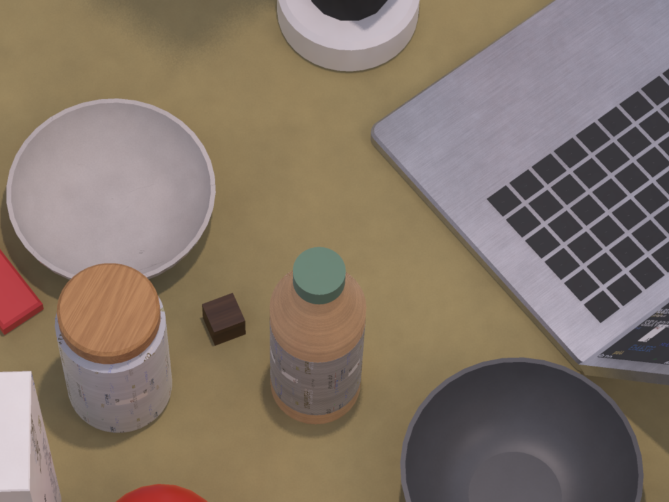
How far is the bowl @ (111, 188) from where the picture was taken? about 1.55 m
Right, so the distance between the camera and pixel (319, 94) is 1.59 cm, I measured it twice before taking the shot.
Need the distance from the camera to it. That 1.59 cm doesn't fit this picture. I'd estimate 1.59 m.
